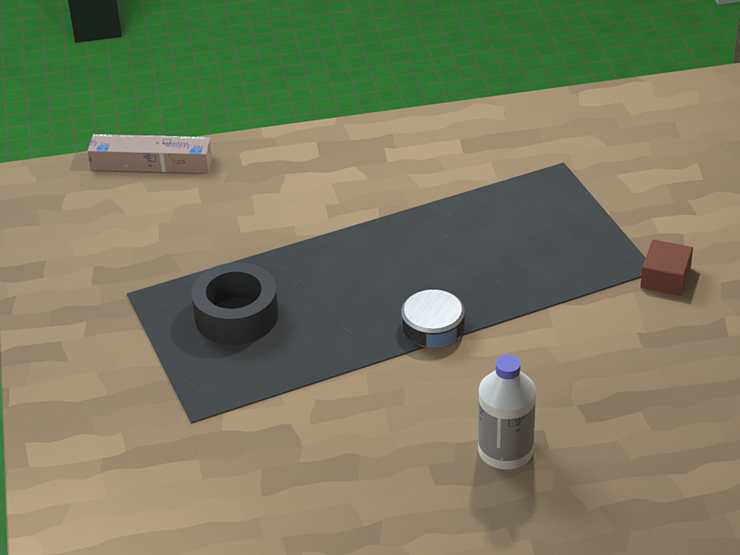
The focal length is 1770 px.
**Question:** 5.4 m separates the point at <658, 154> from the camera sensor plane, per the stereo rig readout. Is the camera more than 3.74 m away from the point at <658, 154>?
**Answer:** yes

